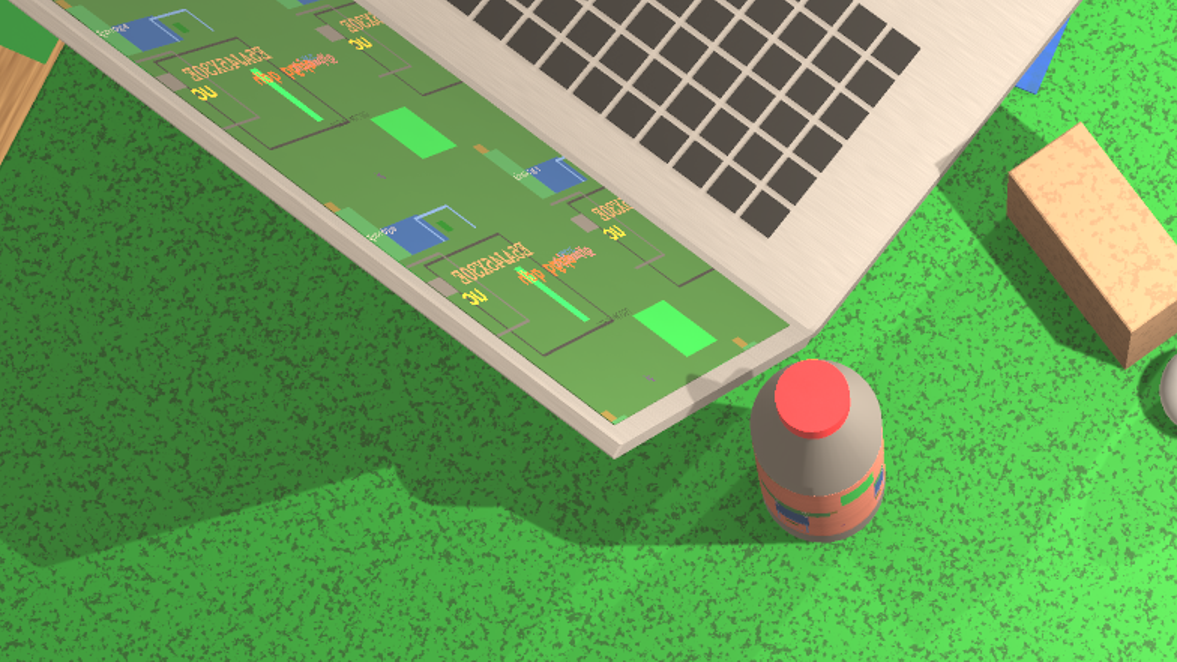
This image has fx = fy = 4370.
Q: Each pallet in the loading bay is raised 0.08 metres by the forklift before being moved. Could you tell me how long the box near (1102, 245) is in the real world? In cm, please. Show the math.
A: Distance from the camera ≈ 188.9 cm
Edges: (1034, 154), (1172, 335)
Size in pixels = √((1172 - 1034)² + (335 - 154)²) = 228 px
Physical size = distance from the camera × size in pixels / focal length = 188.9 × 228 / 4370 = 9.9 cm
